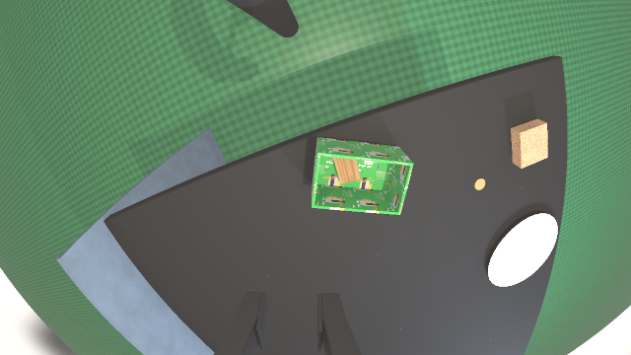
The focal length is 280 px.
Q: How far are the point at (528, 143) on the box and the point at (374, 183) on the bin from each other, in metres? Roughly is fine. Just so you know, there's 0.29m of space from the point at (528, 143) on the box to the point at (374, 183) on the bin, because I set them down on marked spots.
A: 0.29m
